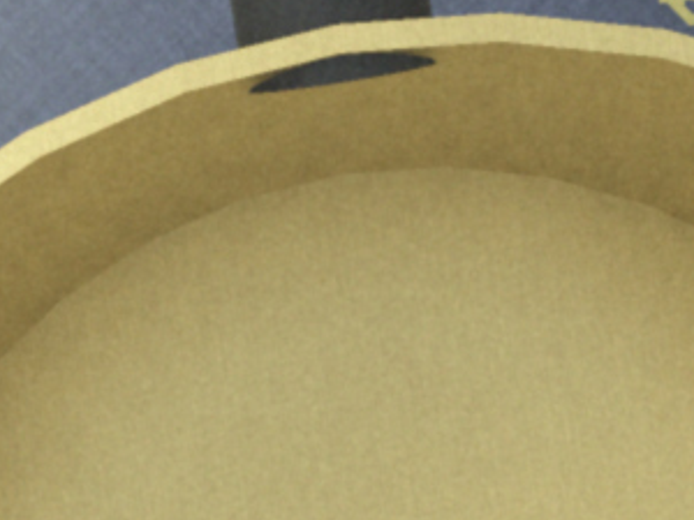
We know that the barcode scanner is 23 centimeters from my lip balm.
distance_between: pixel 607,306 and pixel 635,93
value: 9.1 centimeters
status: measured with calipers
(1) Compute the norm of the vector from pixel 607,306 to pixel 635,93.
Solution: 9.1 centimeters
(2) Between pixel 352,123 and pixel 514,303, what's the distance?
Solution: Roughly 6.6 centimeters
